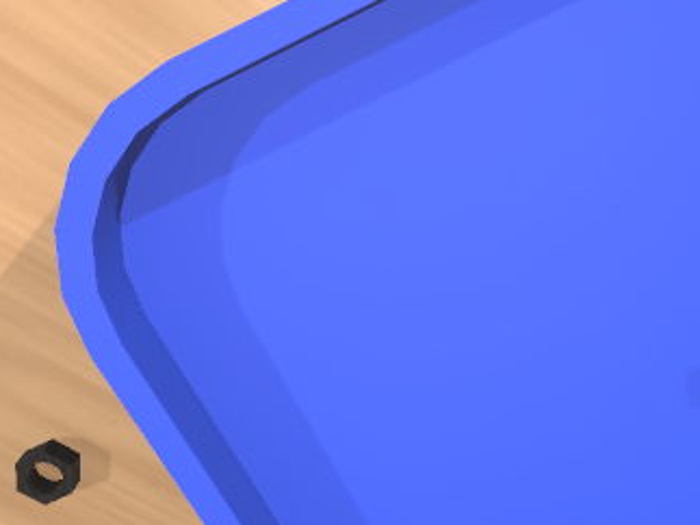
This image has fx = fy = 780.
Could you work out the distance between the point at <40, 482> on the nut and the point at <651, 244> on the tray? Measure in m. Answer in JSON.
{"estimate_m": 0.162}

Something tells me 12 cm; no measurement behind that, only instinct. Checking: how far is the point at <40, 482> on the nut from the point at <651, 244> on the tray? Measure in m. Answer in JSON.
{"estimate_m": 0.162}

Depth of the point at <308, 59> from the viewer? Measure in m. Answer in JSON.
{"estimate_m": 0.174}

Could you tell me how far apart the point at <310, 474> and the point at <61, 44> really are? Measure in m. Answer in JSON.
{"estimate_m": 0.115}

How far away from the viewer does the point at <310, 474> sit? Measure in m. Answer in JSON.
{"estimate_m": 0.199}

